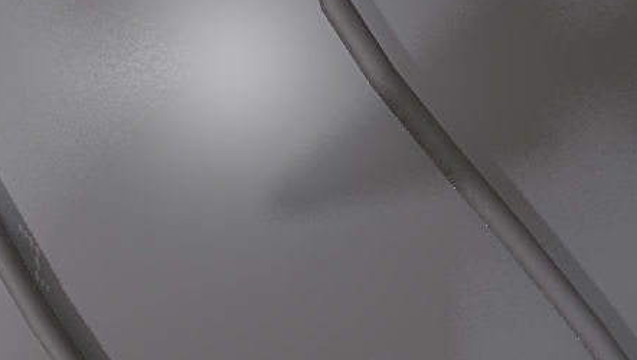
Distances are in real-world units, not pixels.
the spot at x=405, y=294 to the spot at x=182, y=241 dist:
4.8 centimetres
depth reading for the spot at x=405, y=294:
19.3 centimetres
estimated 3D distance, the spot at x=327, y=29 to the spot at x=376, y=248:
4.7 centimetres
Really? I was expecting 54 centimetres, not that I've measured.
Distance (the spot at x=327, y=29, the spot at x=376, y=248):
4.7 centimetres
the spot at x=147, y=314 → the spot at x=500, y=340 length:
7.5 centimetres
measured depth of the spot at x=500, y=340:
19.7 centimetres
